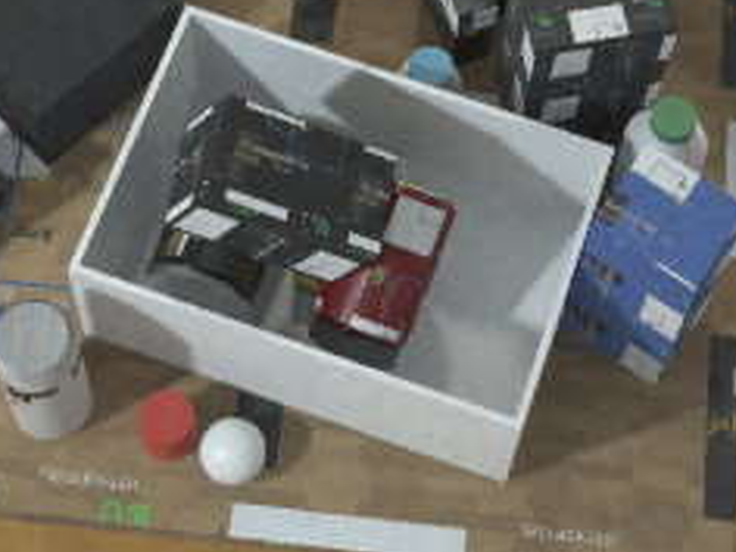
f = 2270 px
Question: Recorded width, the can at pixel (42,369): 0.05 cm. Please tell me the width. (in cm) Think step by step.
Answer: 0.05 cm can't be right, so I'll go by the picture.
Depth: about 138.6 cm
Edges: (0, 383), (80, 356)
Apparent size = sqrt((80 - 0)^2 + (383 - 356)^2) = 84 px
True size = depth * apparent size / focal length = 138.6 * 84 / 2270 = 5.1 cm
